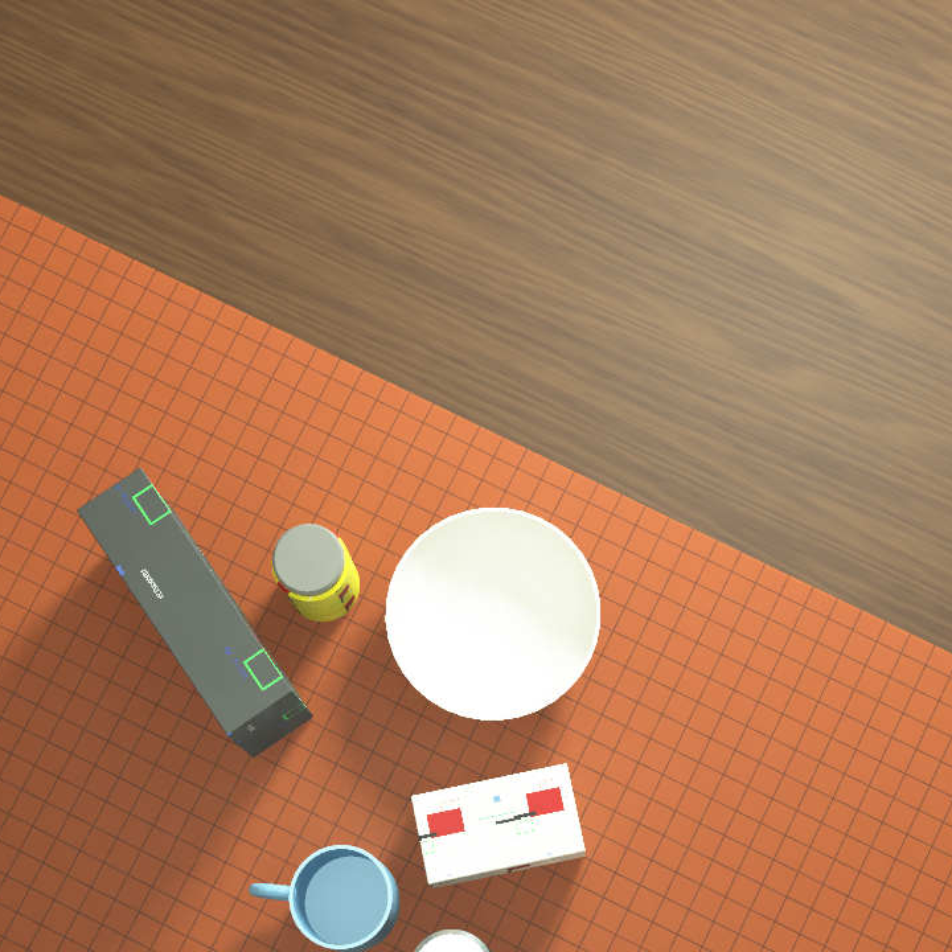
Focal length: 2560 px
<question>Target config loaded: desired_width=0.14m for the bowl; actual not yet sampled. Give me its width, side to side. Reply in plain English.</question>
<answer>The width of the bowl is 0.17m.</answer>
